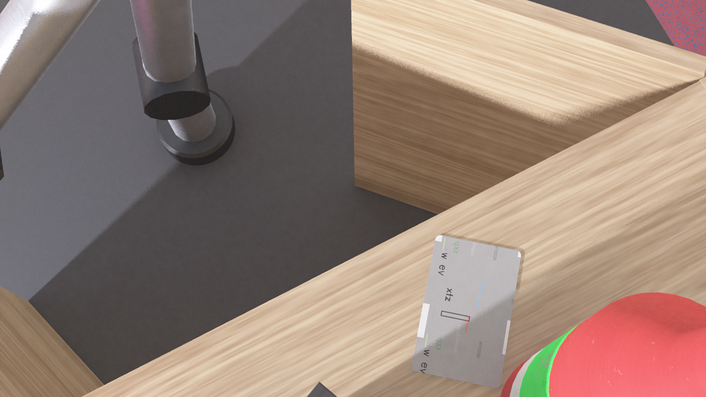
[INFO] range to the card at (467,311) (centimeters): 55.6
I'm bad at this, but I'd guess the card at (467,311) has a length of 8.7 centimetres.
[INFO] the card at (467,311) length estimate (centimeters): 8.5
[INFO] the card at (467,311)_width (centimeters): 5.4
